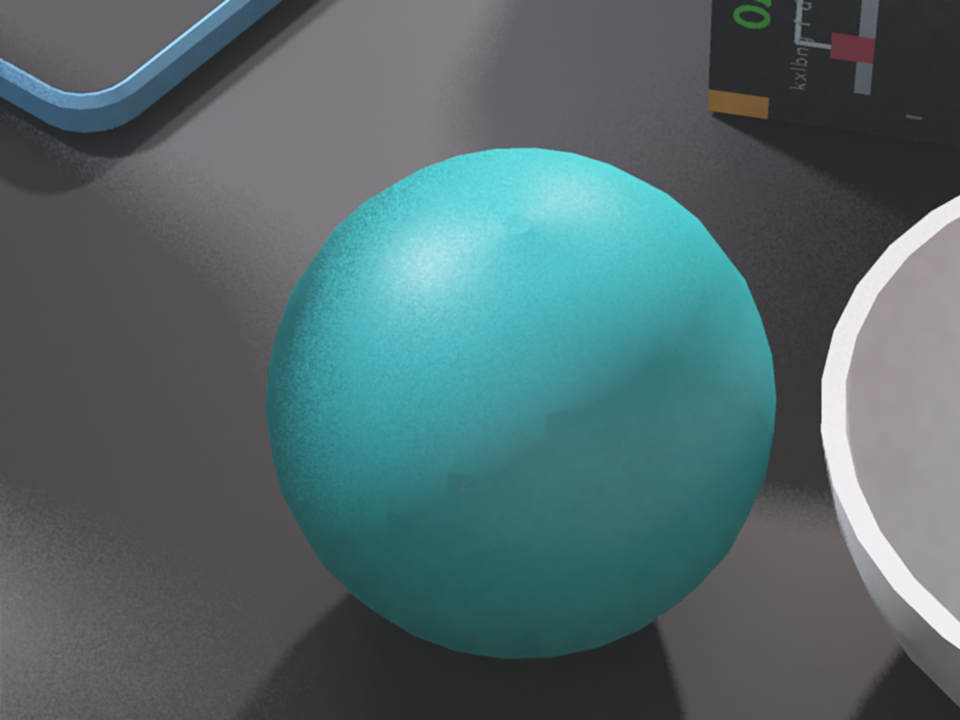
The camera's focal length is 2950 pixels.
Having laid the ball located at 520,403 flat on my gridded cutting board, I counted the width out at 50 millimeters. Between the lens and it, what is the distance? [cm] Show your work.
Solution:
Actual span ≈ 5.0 cm (given)
Edge pixels: (294, 287), (744, 520)
Span in the image = sqrt((744 - 294)^2 + (520 - 287)^2) = 507 px
Depth = focal length * actual span / span in the image = 2950 * 5.0 / 507 = 29.1 cm
